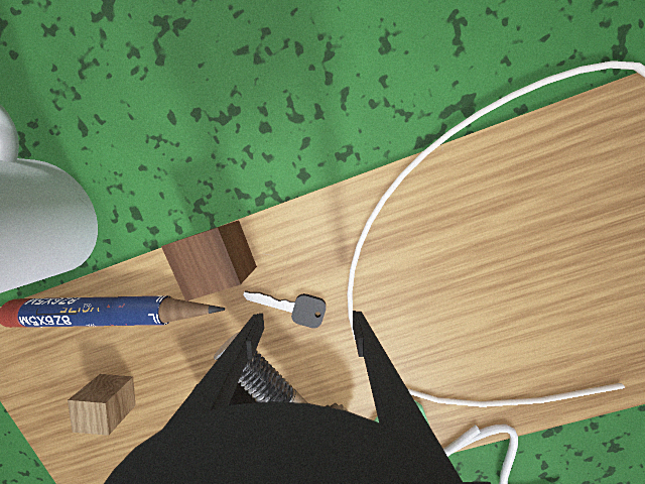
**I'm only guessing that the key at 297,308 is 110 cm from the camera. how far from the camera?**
approximately 17.3 cm

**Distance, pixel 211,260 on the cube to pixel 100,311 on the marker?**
approximately 8.8 cm

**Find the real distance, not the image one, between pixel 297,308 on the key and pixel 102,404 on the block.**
approximately 13.6 cm

